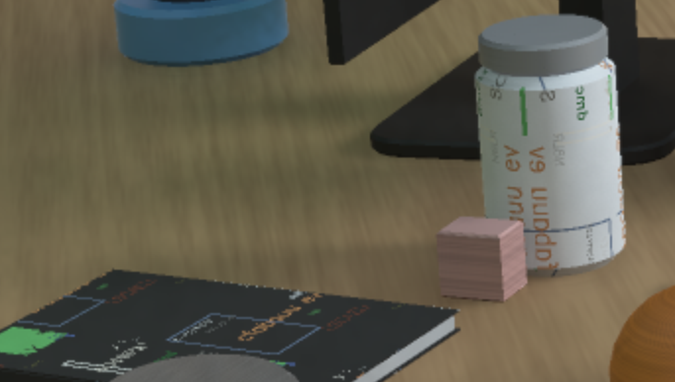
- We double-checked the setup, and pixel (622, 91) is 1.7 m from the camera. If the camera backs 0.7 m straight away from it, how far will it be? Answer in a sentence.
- It works out to 2.4 m.
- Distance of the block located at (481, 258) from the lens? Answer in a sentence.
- The camera is 1.42 m from the block located at (481, 258).
